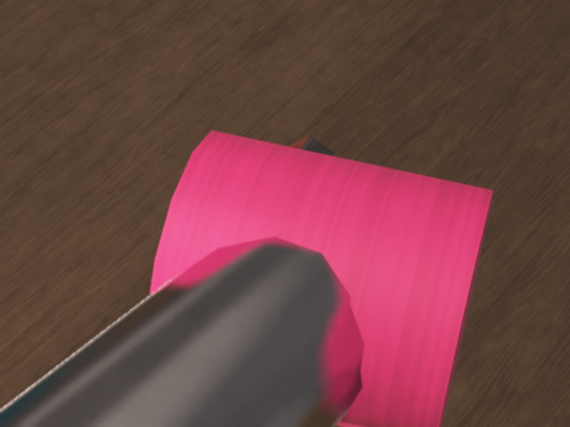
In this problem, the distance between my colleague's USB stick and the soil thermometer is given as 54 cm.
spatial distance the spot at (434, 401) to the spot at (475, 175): 171 cm
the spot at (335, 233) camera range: 44 cm
